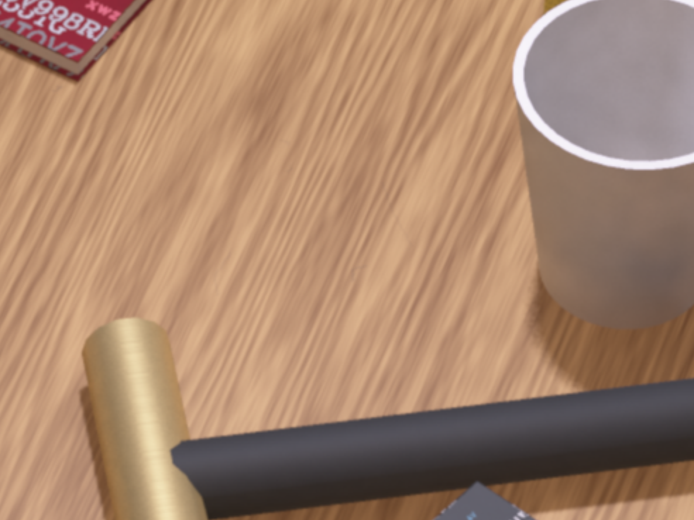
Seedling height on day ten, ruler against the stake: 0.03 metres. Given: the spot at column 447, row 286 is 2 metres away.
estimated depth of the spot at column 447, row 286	2 metres
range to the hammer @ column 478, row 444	1.93 metres
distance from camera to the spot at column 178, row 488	1.91 metres
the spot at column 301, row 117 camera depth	2.05 metres
